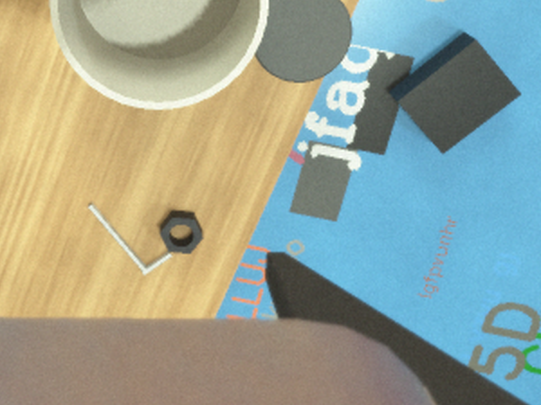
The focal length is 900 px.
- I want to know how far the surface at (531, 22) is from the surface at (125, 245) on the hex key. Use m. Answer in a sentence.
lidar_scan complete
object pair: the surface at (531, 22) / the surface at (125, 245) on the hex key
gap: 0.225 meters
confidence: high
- Going straight from the surface at (125, 245) on the hex key to the surface at (531, 22) covers 0.225 meters.
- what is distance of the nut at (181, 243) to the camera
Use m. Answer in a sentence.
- The range from the camera to the nut at (181, 243) is 0.465 meters.
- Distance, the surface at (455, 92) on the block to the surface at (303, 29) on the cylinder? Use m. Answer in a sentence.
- Going straight from the surface at (455, 92) on the block to the surface at (303, 29) on the cylinder covers 0.083 meters.
